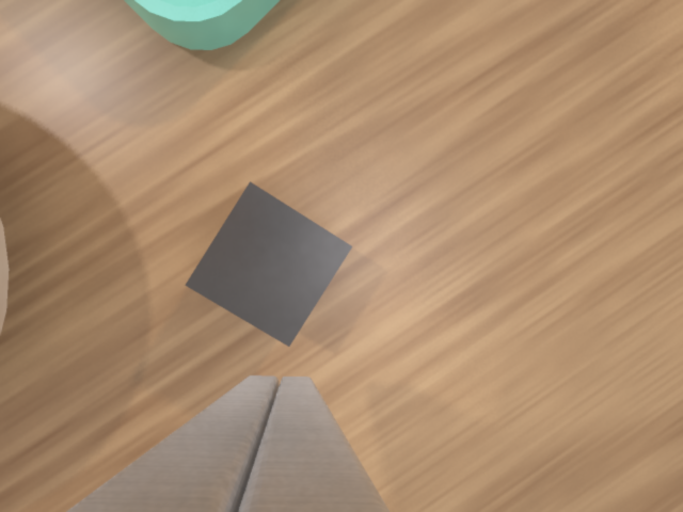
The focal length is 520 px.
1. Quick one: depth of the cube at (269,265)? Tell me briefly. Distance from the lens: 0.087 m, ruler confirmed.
The depth of the cube at (269,265) is 0.087 m.
